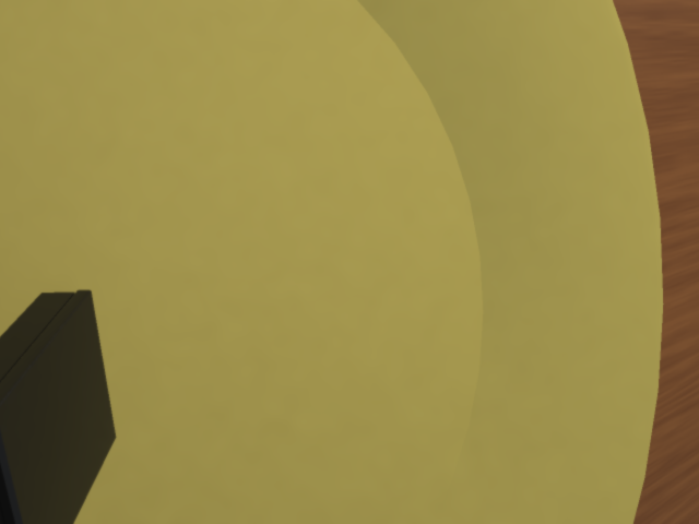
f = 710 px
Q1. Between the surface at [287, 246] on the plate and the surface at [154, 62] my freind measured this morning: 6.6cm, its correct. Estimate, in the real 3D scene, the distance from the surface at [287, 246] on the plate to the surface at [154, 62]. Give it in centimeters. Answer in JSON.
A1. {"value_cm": 6.6}

